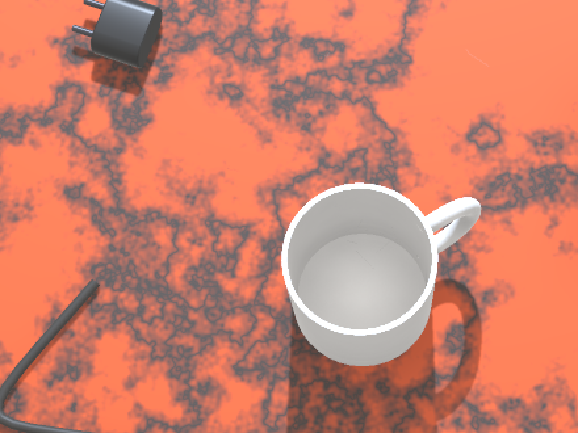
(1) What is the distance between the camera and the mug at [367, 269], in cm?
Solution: 87.5 centimeters
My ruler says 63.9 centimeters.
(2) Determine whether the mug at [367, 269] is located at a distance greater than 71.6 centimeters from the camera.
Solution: nope
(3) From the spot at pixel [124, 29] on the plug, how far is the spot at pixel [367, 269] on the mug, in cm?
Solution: 15.2 centimeters
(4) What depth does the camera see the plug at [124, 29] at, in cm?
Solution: 66 centimeters
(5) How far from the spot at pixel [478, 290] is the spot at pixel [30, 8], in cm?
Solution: 24.2 centimeters
